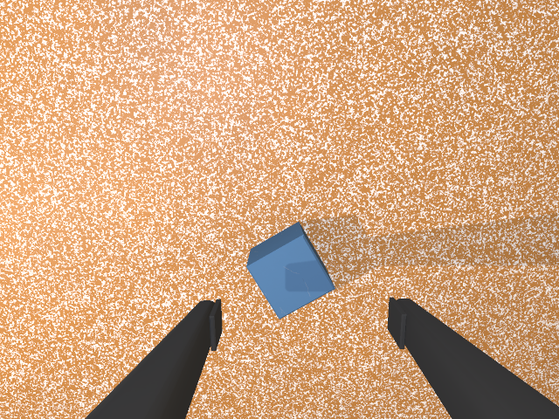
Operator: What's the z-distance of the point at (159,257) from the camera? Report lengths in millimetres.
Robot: about 201 millimetres
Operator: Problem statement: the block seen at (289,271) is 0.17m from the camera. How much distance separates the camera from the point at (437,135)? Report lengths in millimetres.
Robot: about 194 millimetres
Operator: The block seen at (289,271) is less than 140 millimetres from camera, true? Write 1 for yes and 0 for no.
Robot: 0
